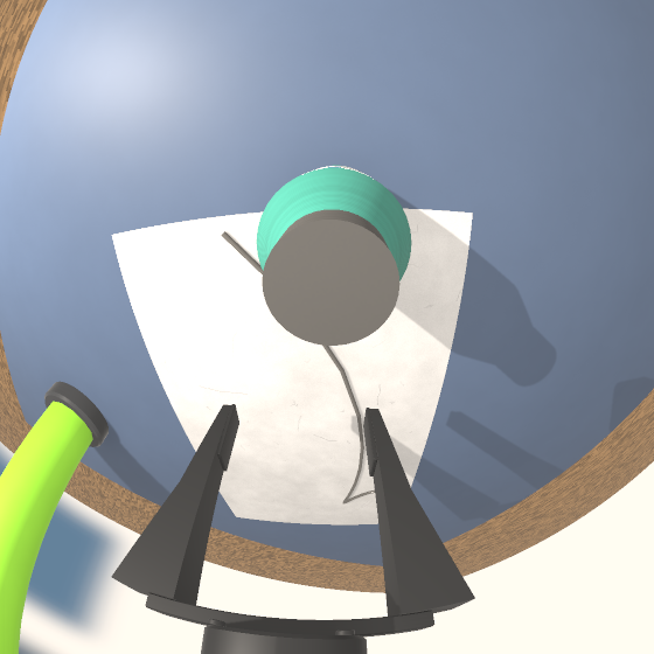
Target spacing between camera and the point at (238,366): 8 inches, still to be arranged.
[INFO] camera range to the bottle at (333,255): 2.4 inches
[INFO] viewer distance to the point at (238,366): 8.3 inches
